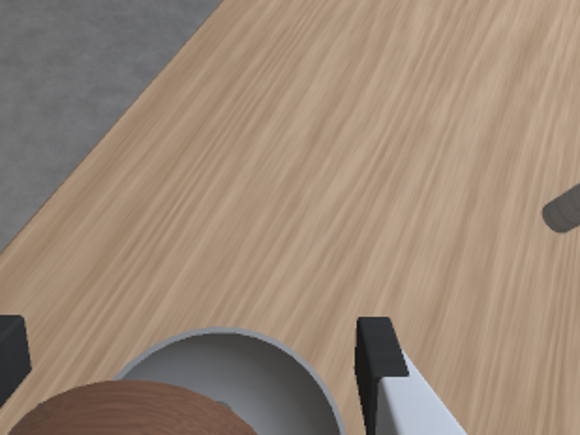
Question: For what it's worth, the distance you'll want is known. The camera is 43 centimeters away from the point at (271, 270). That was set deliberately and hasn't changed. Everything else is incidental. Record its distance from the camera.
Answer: 43 centimeters

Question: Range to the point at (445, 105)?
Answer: 56 centimeters

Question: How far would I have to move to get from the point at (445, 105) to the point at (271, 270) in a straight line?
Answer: 28 centimeters

